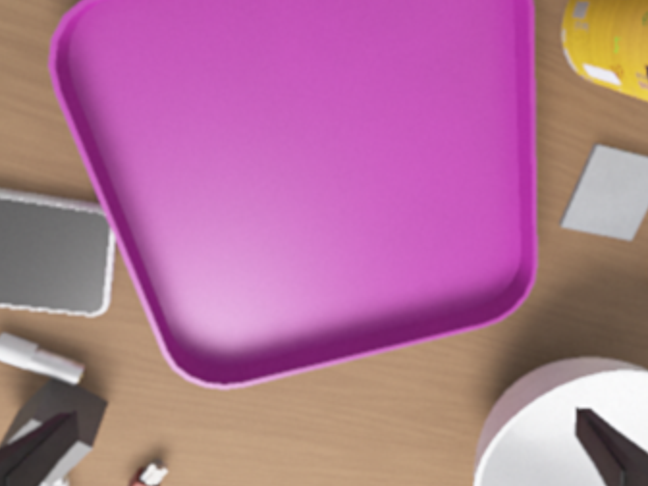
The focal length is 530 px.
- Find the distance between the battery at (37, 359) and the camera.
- Depth: 34.1 cm.
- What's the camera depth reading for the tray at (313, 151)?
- 30.7 cm.
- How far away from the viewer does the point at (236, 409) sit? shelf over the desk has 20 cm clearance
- It's about 39.3 cm away.
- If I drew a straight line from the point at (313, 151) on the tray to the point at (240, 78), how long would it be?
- Roughly 5.7 cm in a straight line.
